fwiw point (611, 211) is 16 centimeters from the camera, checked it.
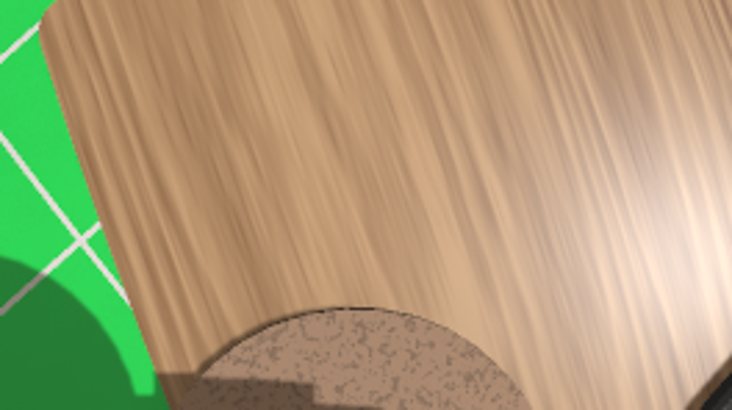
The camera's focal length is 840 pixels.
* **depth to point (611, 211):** 16 centimeters.
